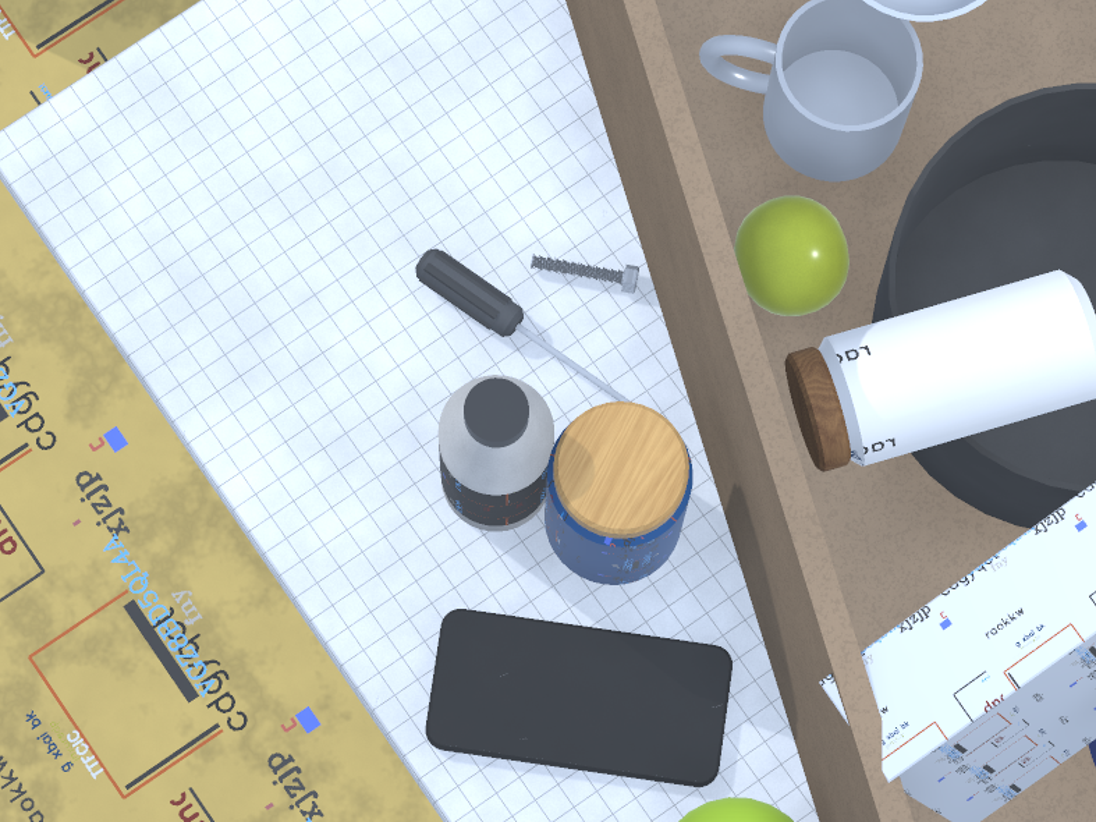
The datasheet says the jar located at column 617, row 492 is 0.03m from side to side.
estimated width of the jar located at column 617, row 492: 0.03m
